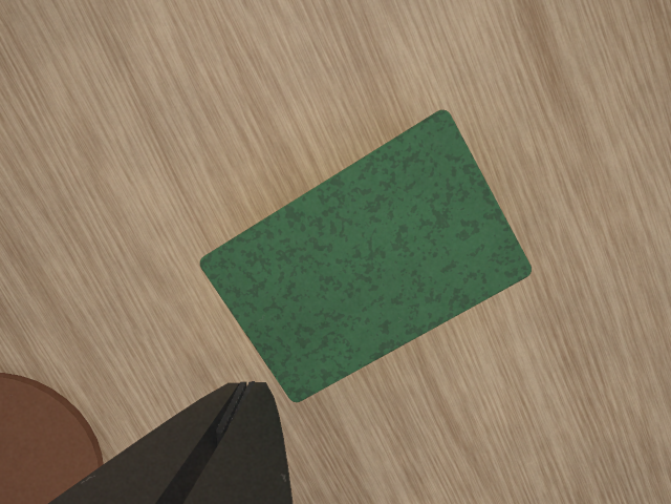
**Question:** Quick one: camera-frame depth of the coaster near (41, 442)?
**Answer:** 19.6 cm.

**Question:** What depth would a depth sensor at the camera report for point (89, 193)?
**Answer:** Looks like 17.7 cm.

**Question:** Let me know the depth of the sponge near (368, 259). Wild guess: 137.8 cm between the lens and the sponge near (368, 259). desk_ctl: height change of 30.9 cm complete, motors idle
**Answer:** The camera is 14.1 cm from the sponge near (368, 259).

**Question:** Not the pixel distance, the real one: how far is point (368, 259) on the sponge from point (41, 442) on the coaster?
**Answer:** About 19.9 cm, straight-line.

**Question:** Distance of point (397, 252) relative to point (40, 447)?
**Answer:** Close to 21.2 cm.

